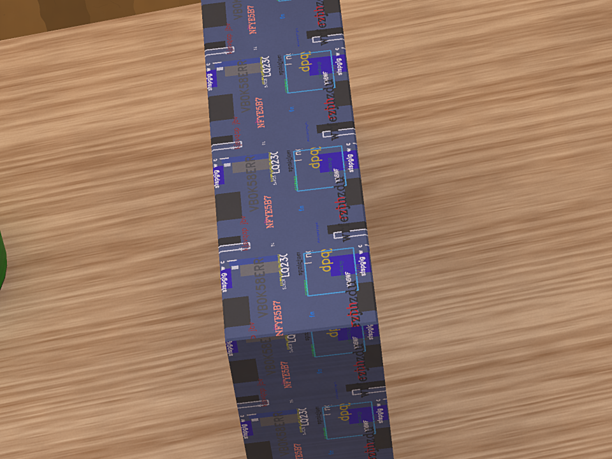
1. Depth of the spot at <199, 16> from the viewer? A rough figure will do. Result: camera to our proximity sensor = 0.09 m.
1.37 m.
